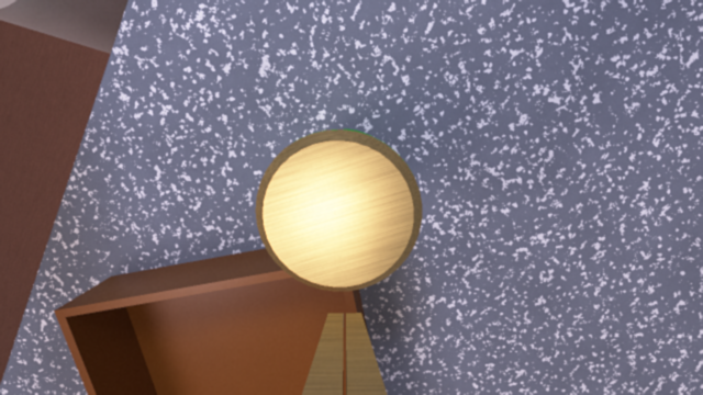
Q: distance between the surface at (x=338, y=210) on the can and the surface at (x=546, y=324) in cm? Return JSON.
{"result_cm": 23.7}
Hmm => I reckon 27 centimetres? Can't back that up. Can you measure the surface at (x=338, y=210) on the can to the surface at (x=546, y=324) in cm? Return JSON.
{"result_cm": 23.7}
